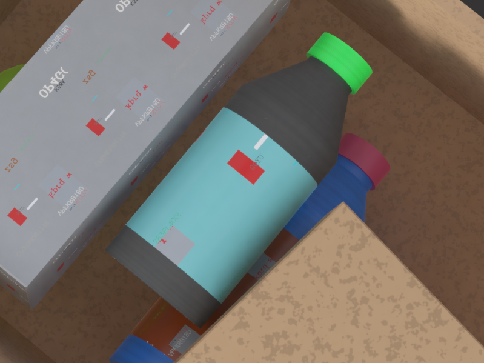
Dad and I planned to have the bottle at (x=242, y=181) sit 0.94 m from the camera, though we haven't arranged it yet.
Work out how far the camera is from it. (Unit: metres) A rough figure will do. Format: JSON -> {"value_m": 0.74}
